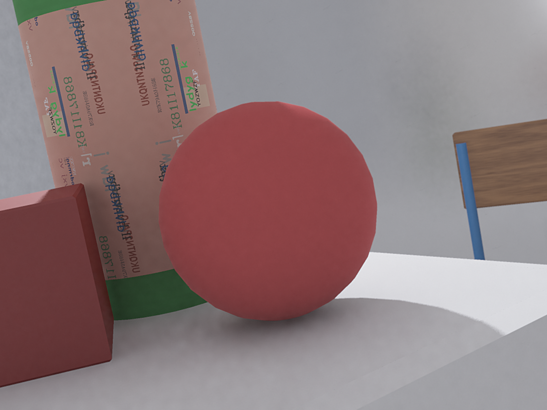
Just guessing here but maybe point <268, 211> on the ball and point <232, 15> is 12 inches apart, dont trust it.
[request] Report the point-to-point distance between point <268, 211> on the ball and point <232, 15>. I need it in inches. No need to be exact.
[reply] 156 inches
